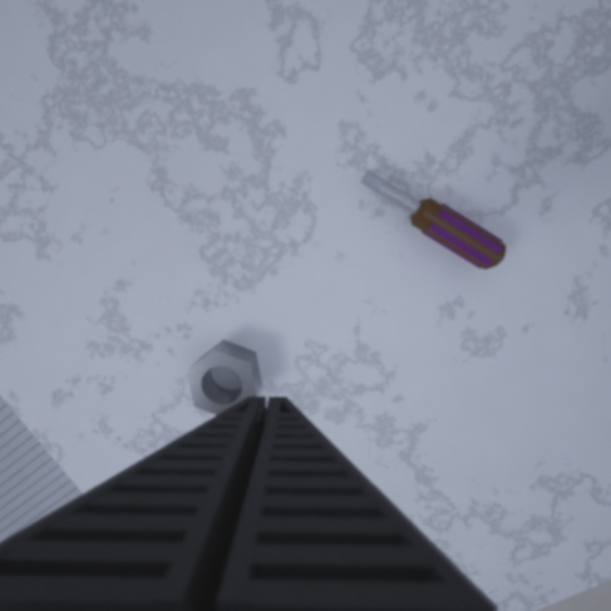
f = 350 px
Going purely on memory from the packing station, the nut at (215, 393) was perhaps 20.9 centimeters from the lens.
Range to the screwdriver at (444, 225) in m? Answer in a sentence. The depth of the screwdriver at (444, 225) is 0.183 m.
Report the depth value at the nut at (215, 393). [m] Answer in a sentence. The camera is separated from the nut at (215, 393) by 0.212 m.
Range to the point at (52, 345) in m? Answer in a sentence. The z-distance from the camera to the point at (52, 345) is 0.22 m.
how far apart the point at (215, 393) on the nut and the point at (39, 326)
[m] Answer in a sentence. The vector from the point at (215, 393) on the nut to the point at (39, 326) has a length of 0.122 m.
